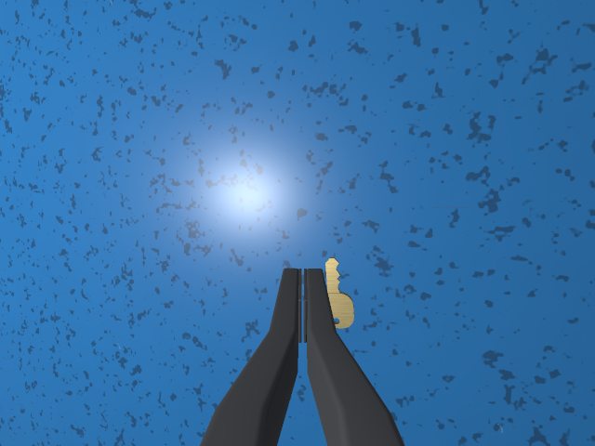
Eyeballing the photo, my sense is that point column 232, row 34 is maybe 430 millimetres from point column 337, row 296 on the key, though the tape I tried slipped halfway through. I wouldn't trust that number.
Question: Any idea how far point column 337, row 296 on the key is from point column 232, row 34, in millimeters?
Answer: 176

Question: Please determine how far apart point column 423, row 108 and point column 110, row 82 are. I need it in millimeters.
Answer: 217

